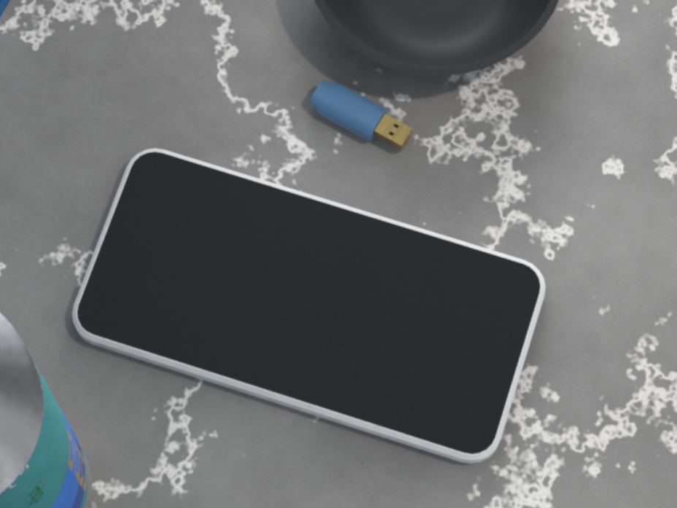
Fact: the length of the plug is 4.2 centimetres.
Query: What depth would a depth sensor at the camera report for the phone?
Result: The camera is 72.1 centimetres from the phone.
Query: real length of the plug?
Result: You said it's 4.2 centimetres.
